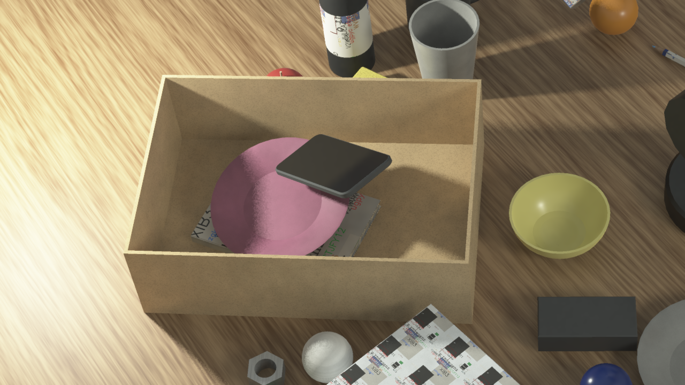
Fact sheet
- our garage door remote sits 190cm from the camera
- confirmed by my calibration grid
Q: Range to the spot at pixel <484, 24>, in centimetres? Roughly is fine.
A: The camera sees the spot at pixel <484, 24> at a depth of 215cm.
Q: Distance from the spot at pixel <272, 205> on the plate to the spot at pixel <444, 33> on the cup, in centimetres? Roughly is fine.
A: As the crow flies, the spot at pixel <444, 33> on the cup to the spot at pixel <272, 205> on the plate is 31cm.
